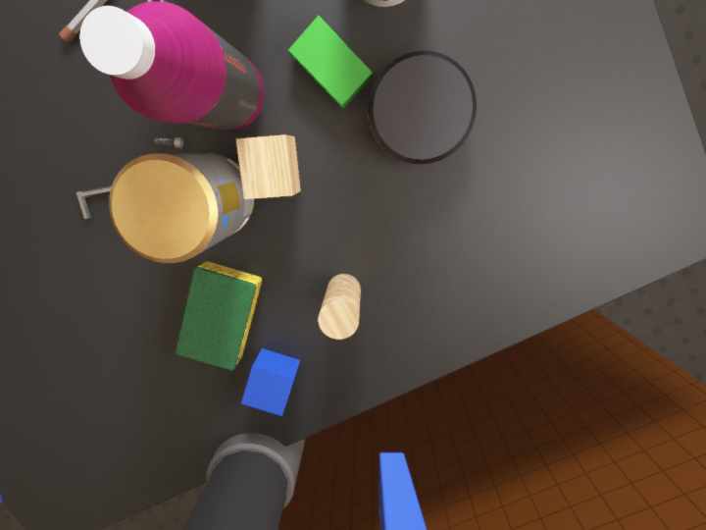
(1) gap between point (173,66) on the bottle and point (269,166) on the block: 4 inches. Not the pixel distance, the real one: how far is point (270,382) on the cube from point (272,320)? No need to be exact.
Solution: The vector from point (270,382) on the cube to point (272,320) has a length of 2 inches.
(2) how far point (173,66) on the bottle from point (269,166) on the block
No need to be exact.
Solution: Taking depth into account, point (173,66) on the bottle and point (269,166) on the block are 4 inches apart.
